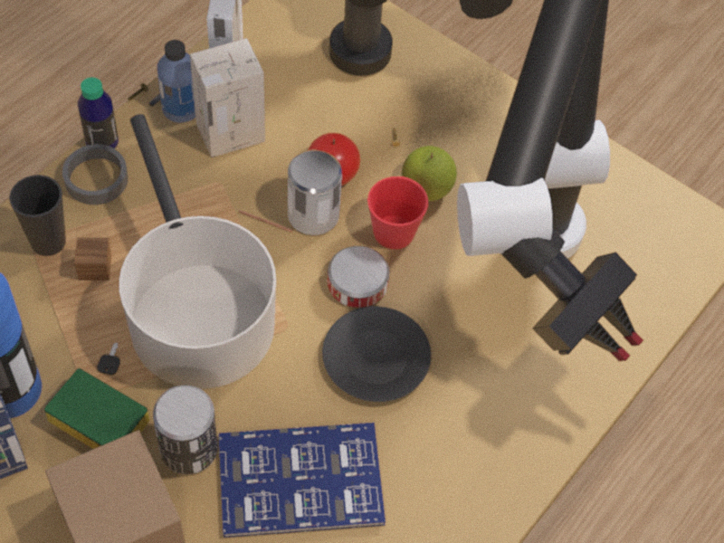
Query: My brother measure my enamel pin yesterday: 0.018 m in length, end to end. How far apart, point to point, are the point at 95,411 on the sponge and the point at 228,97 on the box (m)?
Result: Approximately 0.48 m.
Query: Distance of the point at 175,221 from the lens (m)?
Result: That's 1.72 m.
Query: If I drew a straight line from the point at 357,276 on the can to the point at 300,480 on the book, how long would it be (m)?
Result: I get 0.3 m.
